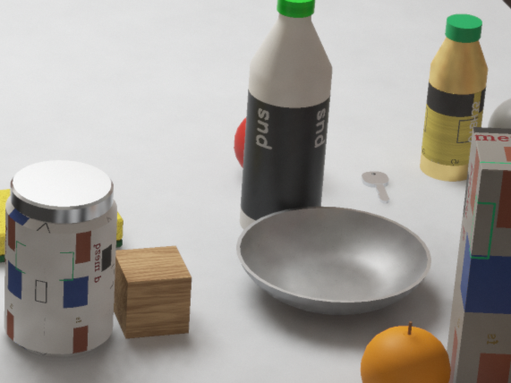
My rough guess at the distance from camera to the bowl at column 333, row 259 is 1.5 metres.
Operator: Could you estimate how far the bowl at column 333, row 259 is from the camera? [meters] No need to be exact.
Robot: 2.1
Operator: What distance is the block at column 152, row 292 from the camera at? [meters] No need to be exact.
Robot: 1.9
